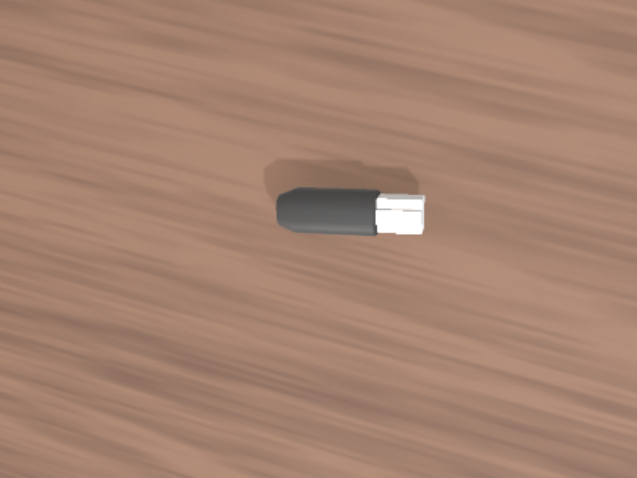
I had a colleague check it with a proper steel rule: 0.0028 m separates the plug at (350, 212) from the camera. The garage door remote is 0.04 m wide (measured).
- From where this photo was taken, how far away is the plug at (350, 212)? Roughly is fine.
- It looks closer to 0.29 m, so I'd double-check that 0.0028 m.
